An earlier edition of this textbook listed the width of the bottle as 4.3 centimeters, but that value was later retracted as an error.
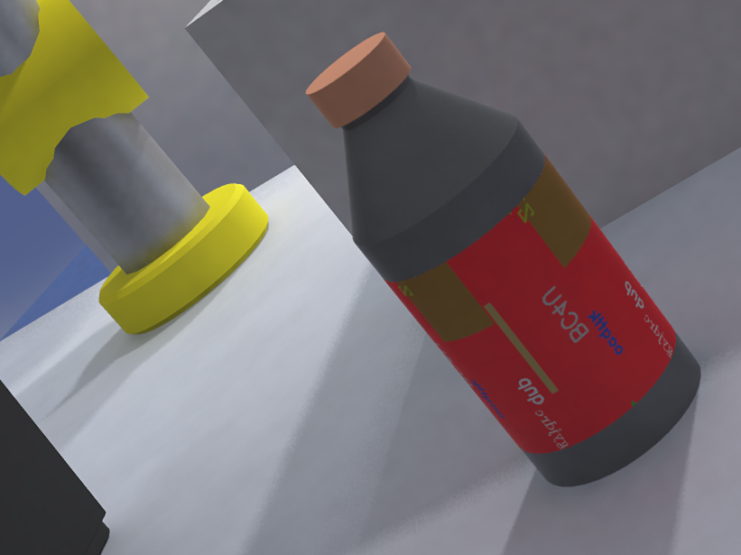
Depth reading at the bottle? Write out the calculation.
Physical span ≈ 6.2 cm
Edge pixels: (413, 315), (574, 194)
Apparent span = √((574 − 413)² + (315 − 194)²) = 201 px
Focal length ≈ 1540 px
Depth = focal length × physical span / apparent span = 1540 × 6.2 / 201 = 47.5 cm
